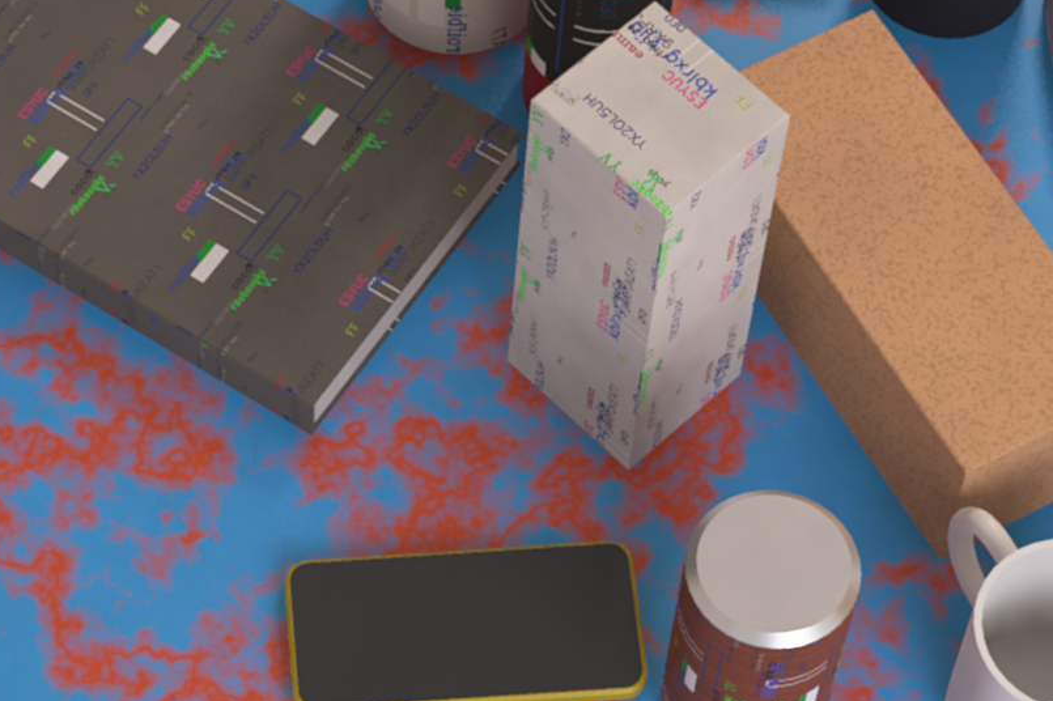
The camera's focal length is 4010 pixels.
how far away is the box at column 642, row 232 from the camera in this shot 1.5 m
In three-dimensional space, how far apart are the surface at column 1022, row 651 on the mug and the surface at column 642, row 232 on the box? 0.25 m
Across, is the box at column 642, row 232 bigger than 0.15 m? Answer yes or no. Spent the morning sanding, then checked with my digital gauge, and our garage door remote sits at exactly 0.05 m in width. no
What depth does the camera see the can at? 1.48 m
